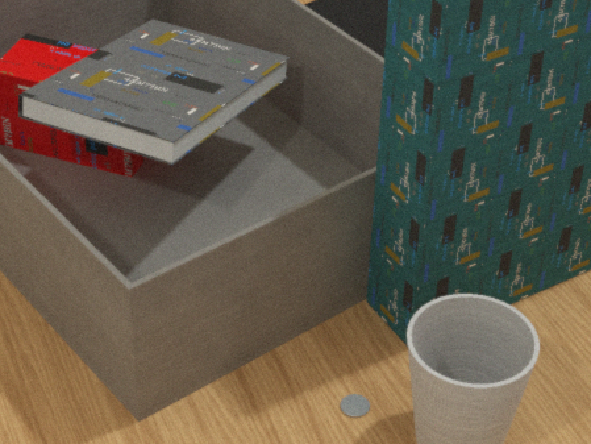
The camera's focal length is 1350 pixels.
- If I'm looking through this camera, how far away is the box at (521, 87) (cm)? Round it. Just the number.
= 87
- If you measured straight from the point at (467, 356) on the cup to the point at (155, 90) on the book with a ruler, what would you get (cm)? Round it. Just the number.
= 31
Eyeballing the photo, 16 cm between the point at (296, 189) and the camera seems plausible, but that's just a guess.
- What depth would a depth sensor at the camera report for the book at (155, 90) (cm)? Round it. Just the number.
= 102
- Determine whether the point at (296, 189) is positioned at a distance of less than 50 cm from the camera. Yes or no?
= no
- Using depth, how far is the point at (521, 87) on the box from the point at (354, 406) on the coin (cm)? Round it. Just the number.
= 24
